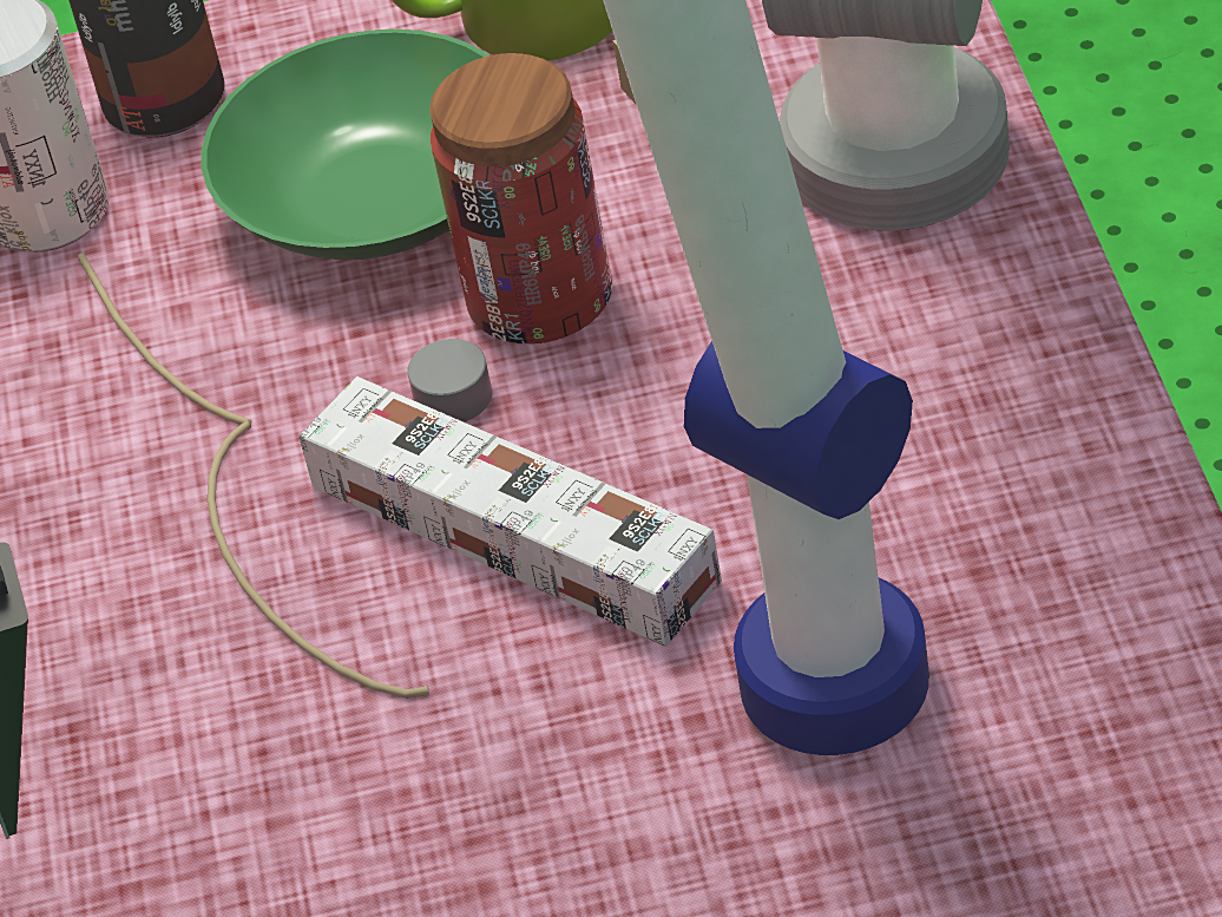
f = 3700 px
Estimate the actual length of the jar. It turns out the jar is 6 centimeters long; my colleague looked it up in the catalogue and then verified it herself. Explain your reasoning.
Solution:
Physical size = 6.0 cm, as given
No estimate is needed, so the answer is 6.0 cm.
